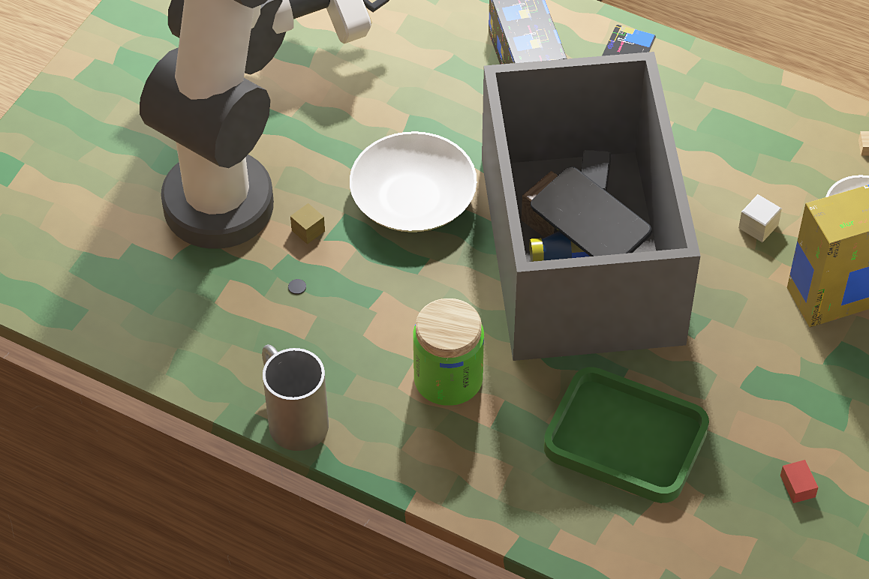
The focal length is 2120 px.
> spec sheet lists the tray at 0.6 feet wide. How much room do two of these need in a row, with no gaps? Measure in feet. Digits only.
1.2
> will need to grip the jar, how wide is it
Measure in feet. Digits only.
0.3
